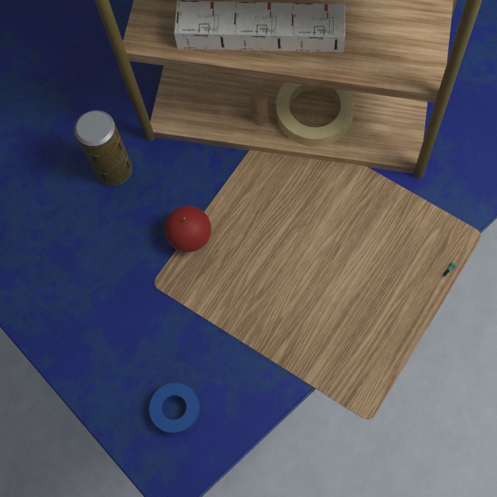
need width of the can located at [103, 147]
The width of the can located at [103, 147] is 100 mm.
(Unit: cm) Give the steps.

Real size = 10.0 cm (from the question)
No estimate is needed, so the answer is 10.0 cm.
